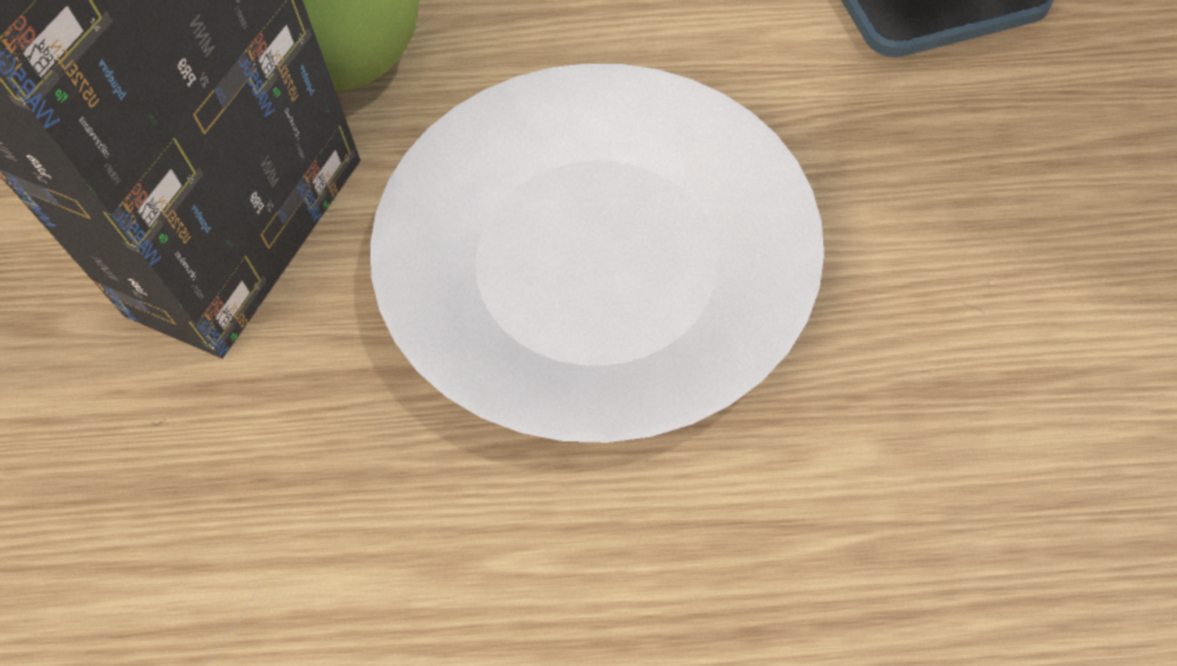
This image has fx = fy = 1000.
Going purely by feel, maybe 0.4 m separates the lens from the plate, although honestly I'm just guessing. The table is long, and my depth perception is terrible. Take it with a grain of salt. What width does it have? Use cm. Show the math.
Distance ≈ 32.4 cm
Edge pixels: (371, 253), (823, 253)
Span in the image = 823 − 371 = 452 px
Real span = distance × span in the image ÷ focal length = 32.4 × 452 ÷ 1000 = 14.6 cm
